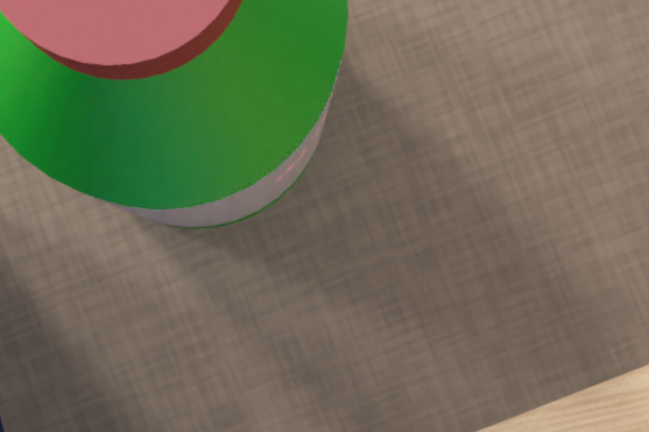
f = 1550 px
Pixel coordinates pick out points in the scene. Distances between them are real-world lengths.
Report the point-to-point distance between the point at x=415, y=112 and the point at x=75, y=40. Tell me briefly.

About 178 mm apart.

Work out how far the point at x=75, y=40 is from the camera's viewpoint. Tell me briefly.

166 mm, roughly.

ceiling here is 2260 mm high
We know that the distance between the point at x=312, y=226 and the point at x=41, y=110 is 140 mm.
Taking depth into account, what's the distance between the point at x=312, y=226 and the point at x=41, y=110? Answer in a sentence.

I'll go with the given 140 mm.

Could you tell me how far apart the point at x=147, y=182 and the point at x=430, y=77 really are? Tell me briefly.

Straight line: 138 mm.

